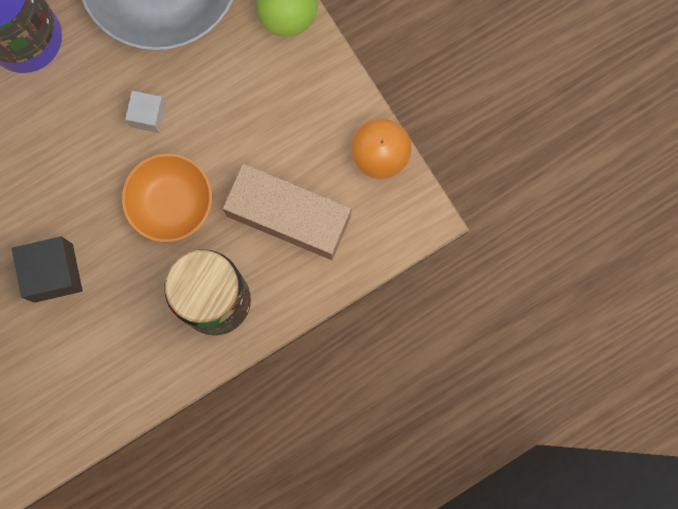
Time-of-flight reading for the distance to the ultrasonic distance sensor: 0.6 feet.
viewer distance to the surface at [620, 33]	6.7 feet
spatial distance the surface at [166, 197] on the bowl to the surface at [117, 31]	0.7 feet
